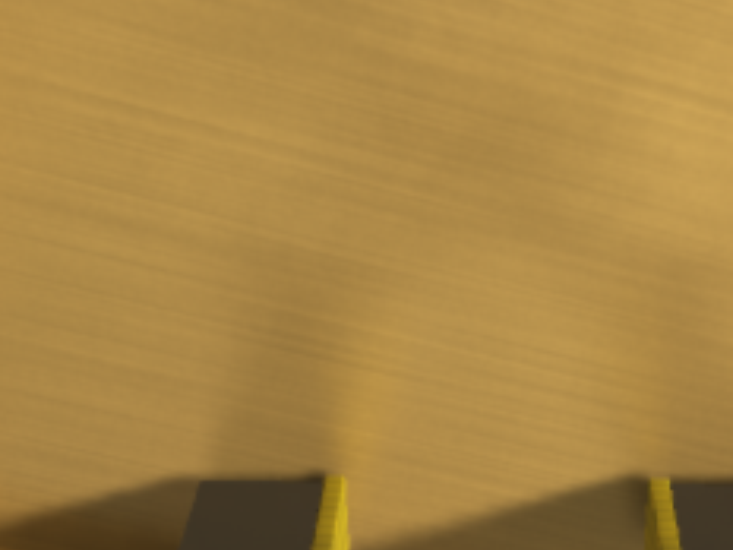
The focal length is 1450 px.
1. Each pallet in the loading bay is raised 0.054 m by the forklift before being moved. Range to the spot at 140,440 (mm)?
156 millimeters
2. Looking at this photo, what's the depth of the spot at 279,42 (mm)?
136 millimeters
